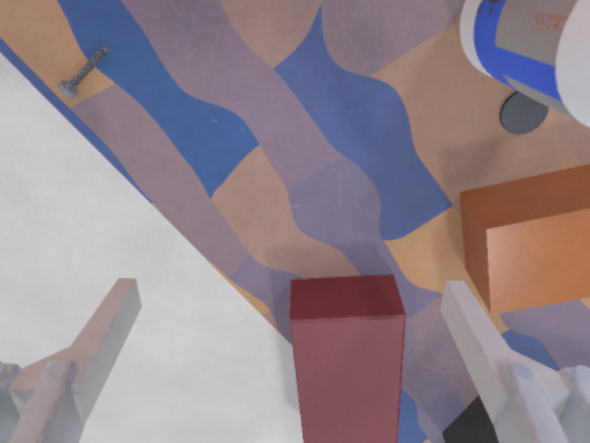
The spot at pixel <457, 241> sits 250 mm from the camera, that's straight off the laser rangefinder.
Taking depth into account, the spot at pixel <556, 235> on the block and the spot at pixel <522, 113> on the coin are 61 mm apart.
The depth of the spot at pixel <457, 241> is 250 mm.
